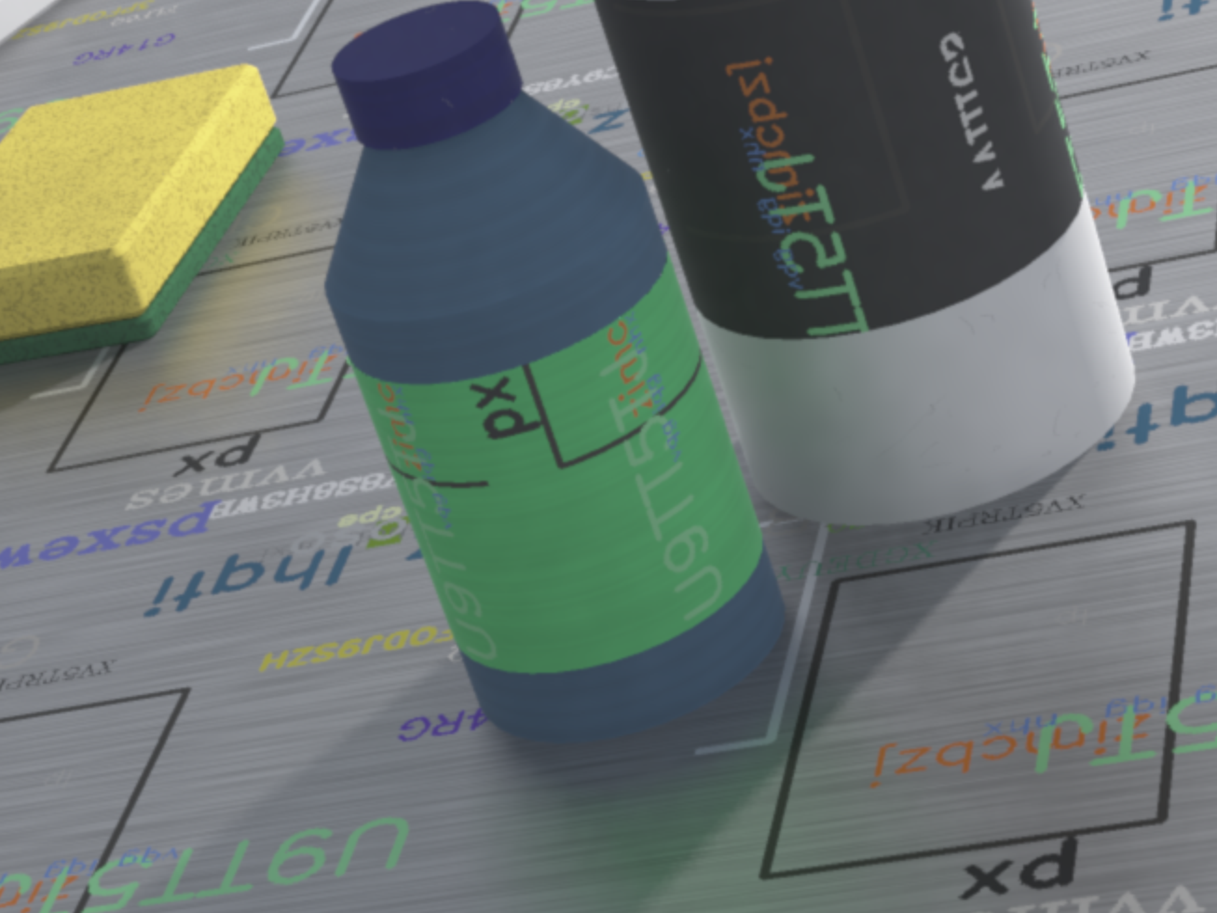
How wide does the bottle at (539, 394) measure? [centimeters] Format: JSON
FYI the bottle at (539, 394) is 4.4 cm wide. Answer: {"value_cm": 4.4}
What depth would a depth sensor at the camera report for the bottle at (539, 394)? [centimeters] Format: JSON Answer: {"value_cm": 49.9}
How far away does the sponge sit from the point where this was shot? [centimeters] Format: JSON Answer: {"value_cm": 70.1}
